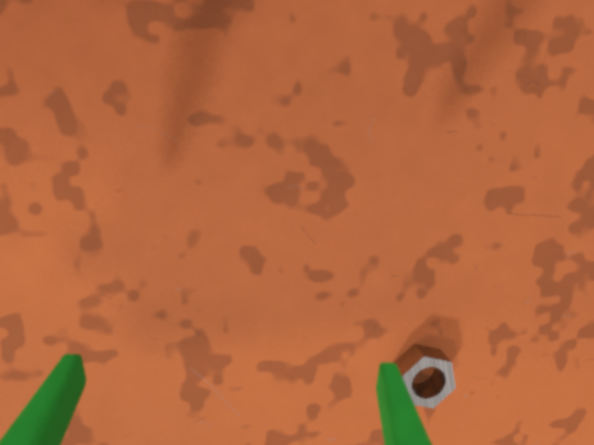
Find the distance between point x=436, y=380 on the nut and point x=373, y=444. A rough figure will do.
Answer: 1 inch.
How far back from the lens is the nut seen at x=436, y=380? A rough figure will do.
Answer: 6 inches.
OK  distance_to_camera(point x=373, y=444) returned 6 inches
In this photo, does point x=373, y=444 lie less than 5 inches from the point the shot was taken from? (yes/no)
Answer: No.
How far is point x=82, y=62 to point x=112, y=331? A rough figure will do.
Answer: 2 inches.
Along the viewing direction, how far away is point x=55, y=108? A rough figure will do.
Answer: 5 inches.
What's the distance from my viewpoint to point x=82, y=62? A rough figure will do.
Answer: 5 inches.
